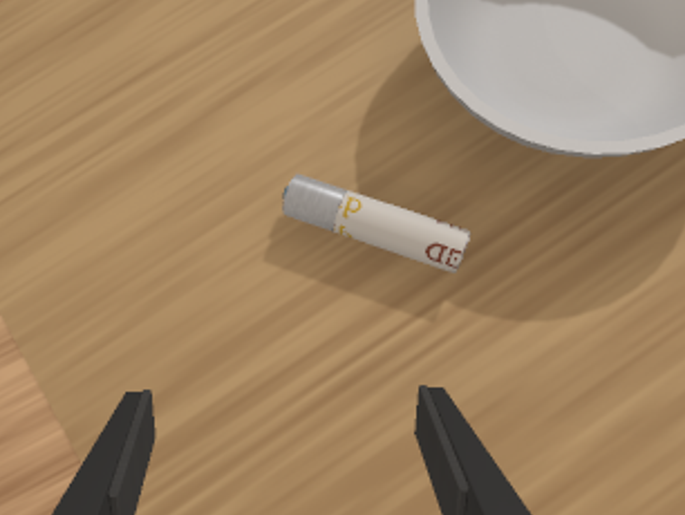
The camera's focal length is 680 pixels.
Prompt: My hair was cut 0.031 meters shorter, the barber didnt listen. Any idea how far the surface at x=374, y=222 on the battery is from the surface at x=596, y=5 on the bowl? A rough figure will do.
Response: My estimate is 0.08 meters.

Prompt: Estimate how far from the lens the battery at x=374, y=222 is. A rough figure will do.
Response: The battery at x=374, y=222 sits about 0.16 meters away.

